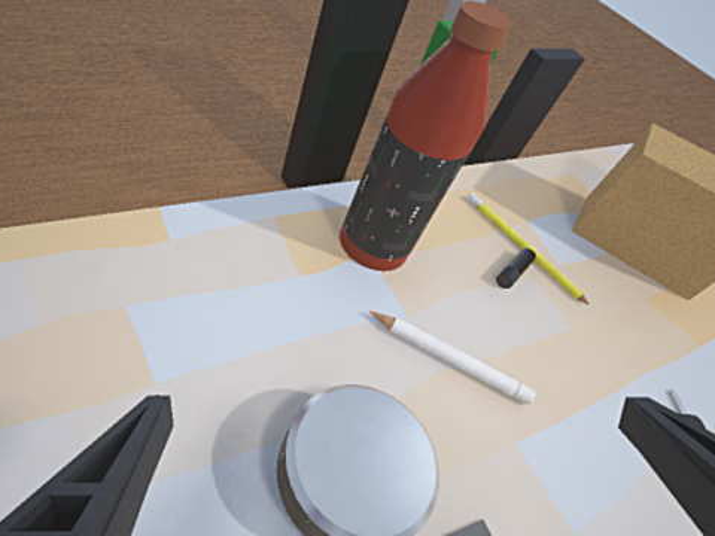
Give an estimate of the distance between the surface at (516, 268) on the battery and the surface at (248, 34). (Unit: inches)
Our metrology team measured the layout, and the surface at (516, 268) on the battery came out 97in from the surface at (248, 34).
97in.
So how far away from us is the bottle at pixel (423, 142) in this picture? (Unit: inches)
About 12.1in.
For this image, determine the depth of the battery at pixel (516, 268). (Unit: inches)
About 16.8in.
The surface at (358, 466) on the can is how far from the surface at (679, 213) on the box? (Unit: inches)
About 14.7in.
